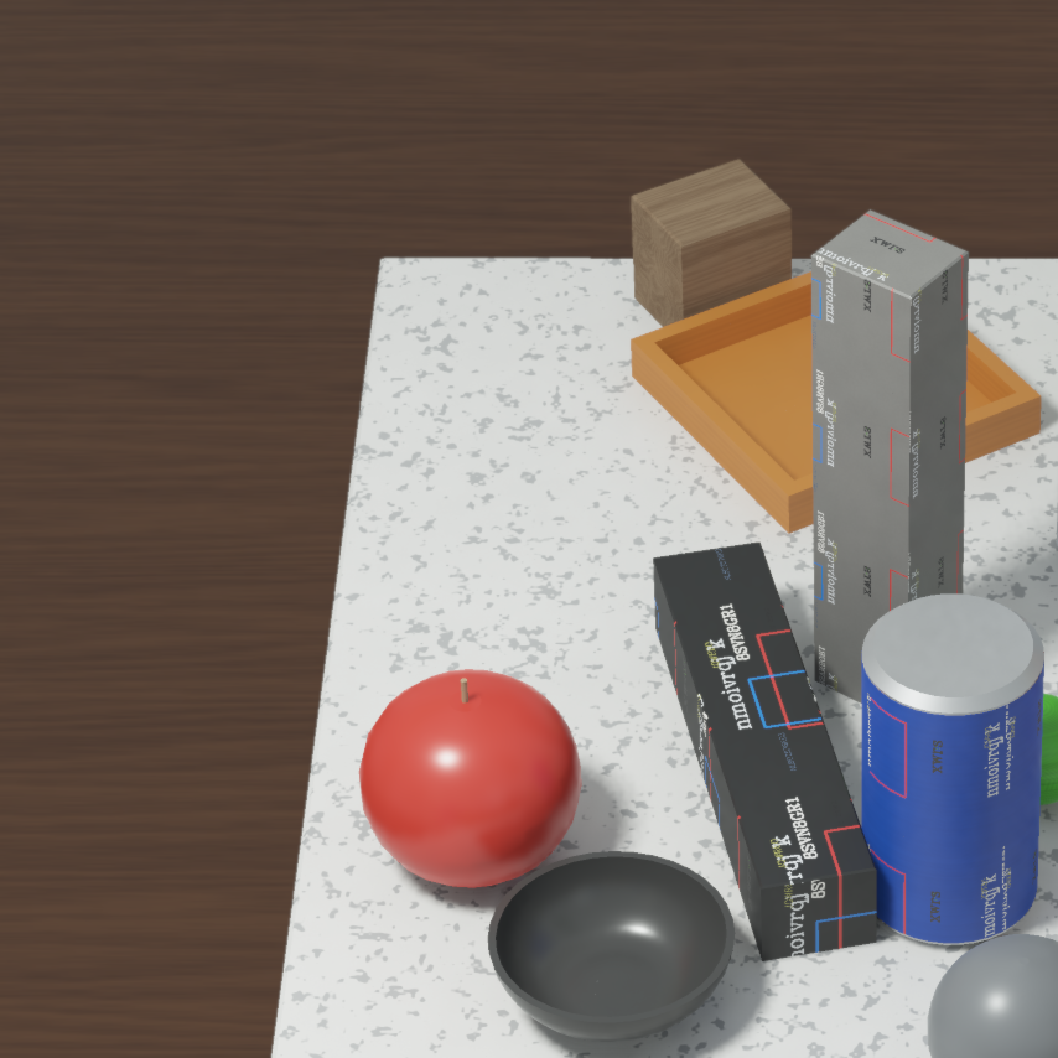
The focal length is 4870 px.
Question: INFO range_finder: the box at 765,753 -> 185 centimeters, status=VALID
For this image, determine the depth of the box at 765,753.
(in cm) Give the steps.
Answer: Distance = 185.0 cm (given)
There's nothing to calculate: the depth is 185.0 cm.
